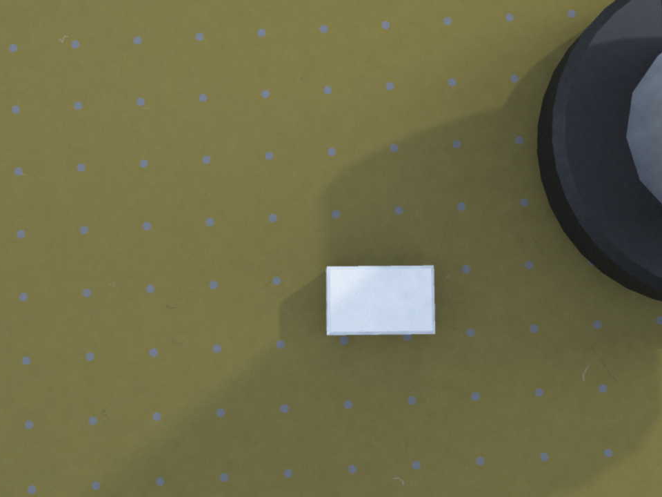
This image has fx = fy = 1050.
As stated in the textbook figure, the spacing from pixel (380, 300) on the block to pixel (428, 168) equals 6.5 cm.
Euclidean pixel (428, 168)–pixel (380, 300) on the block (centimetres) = 6.5
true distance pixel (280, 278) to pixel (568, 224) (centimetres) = 11.7
